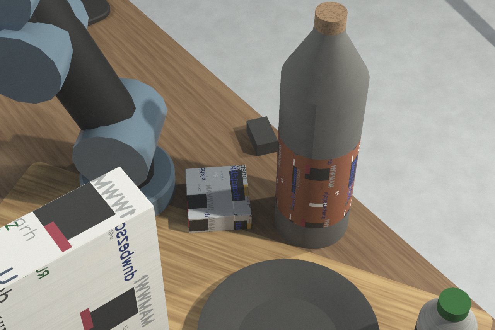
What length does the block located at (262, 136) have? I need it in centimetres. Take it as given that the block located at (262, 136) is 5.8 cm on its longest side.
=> 5.8 cm
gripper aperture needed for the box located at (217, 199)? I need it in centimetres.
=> 8.5 cm
